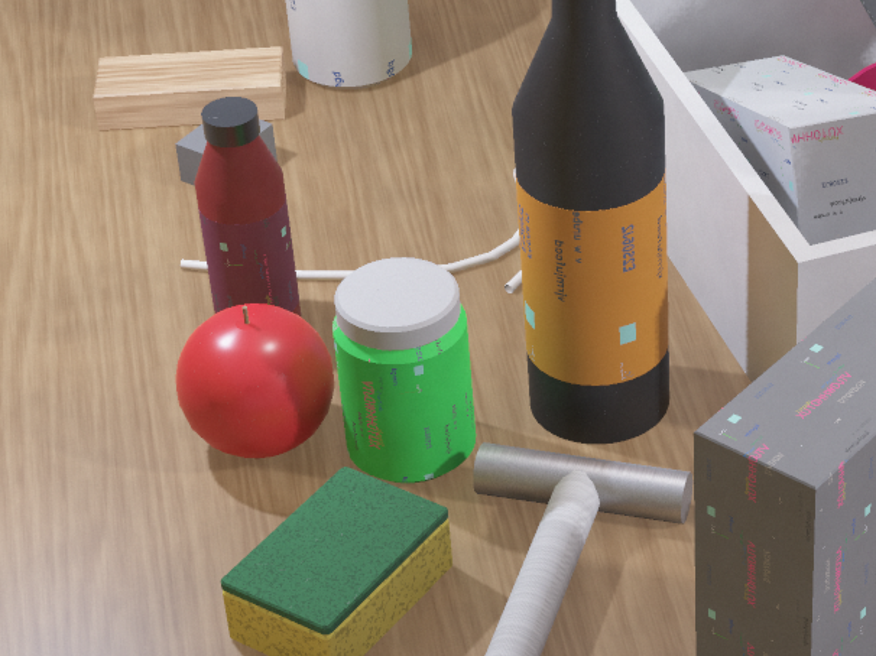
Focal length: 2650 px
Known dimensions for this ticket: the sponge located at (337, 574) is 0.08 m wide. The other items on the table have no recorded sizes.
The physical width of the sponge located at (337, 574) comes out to 0.08 m.
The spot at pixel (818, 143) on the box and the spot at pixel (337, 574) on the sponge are 0.36 m apart.
